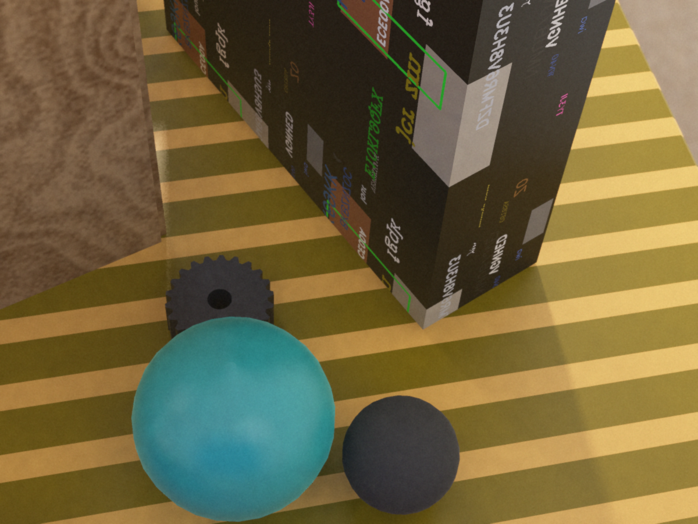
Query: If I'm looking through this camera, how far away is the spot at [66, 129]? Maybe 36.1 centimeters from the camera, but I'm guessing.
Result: 40.2 centimeters
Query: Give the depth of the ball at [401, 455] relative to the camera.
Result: 38.6 centimeters
